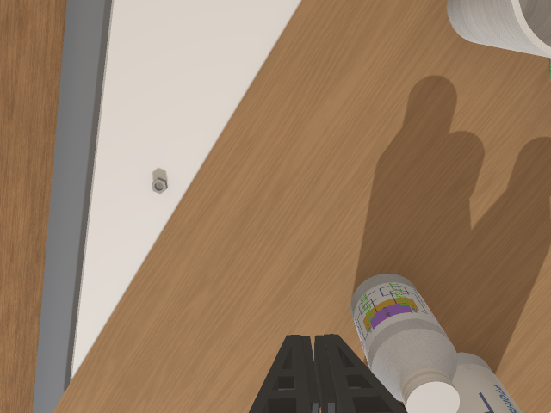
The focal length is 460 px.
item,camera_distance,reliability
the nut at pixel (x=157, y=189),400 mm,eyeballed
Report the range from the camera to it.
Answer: I'd say 328 mm.
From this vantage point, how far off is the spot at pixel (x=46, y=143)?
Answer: Around 884 mm.
